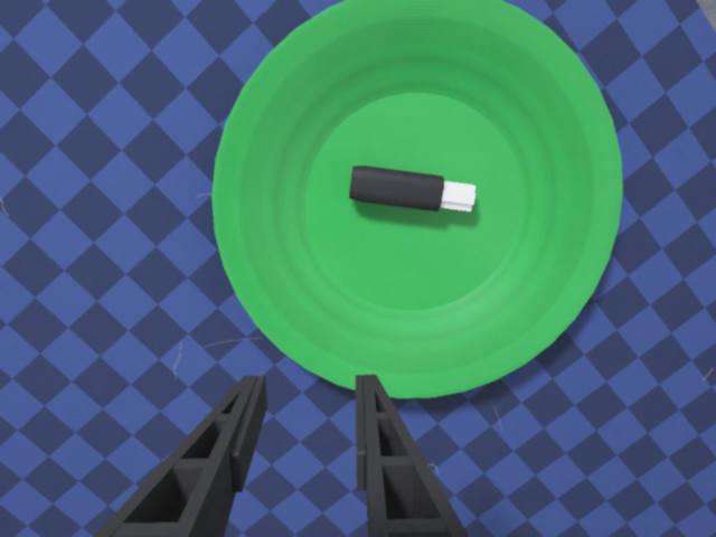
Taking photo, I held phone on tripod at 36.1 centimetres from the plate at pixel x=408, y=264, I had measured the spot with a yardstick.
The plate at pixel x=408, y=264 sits 36.1 centimetres from the camera.
